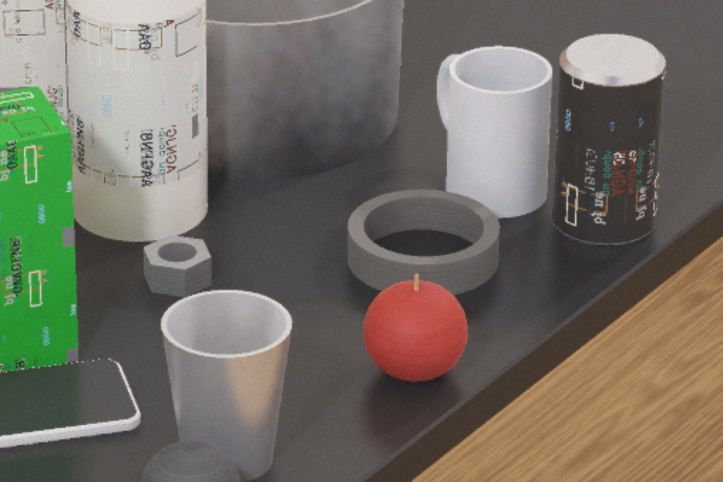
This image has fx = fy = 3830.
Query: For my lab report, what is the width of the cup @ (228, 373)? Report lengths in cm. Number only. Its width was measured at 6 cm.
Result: 6
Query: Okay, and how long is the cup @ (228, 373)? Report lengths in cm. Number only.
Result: 9
